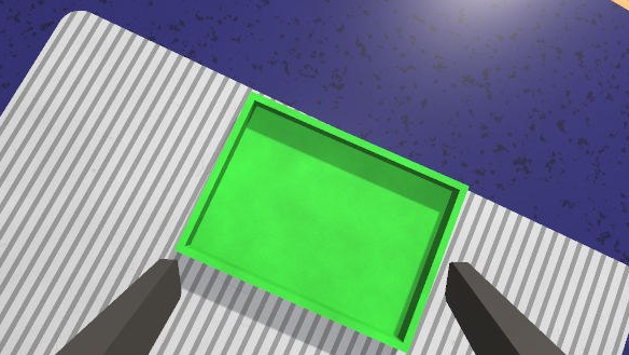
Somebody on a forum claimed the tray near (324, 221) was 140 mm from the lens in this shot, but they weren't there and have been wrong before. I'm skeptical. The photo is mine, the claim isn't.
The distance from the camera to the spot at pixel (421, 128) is 245 mm.
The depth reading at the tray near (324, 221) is 230 mm.
